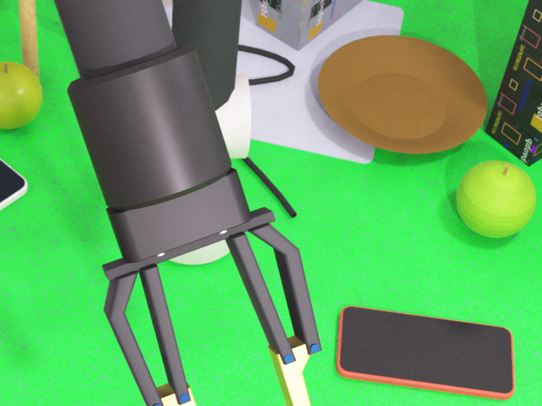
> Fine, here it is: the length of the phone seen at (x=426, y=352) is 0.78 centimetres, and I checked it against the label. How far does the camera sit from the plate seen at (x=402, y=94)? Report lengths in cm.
118.8 centimetres
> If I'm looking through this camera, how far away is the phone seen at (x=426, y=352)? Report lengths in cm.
99.2 centimetres
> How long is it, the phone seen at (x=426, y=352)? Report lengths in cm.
It looks closer to 14.2 centimetres, so I'd double-check that 0.78 centimetres.
